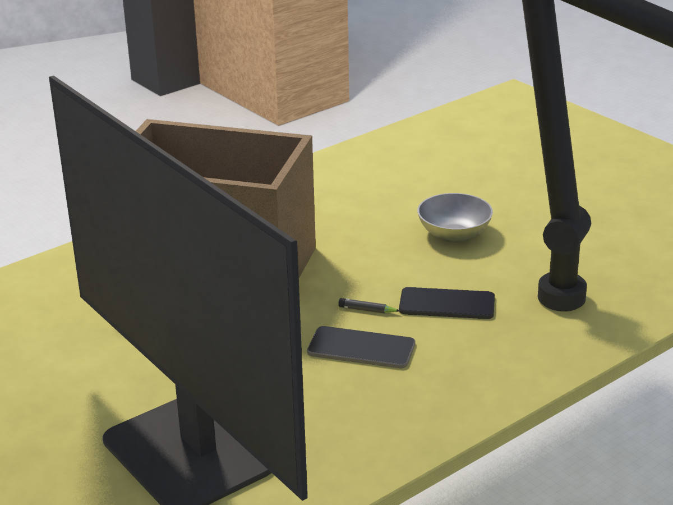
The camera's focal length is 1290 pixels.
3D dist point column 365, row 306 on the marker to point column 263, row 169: 0.31 metres
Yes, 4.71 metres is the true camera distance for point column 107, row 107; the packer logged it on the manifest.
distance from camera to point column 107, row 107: 4.71 metres
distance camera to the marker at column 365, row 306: 2.12 metres
